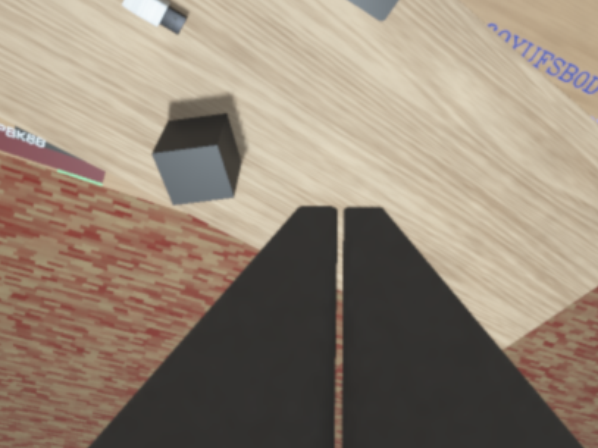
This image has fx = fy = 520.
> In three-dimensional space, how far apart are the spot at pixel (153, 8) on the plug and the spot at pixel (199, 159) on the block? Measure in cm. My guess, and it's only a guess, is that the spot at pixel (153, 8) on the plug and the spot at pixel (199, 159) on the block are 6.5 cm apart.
9.1
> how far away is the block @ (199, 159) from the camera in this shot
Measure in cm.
32.2
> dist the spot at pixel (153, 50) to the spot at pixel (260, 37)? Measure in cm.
6.7
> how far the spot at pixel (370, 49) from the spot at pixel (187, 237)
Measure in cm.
139.6
